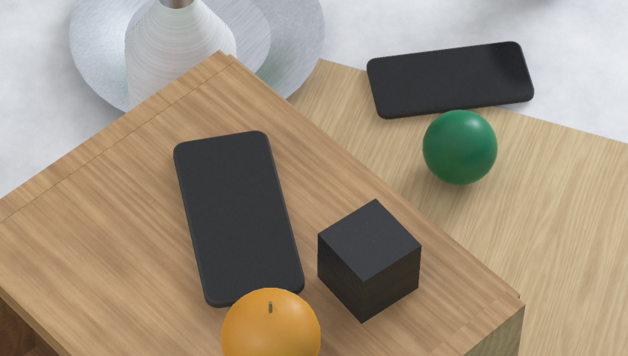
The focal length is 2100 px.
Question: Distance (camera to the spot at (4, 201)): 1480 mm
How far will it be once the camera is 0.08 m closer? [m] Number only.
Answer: 1.4

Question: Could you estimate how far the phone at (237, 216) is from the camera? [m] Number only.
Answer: 1.46

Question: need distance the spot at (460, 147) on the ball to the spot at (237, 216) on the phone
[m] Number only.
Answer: 0.4

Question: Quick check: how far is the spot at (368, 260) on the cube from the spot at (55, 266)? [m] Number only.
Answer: 0.22

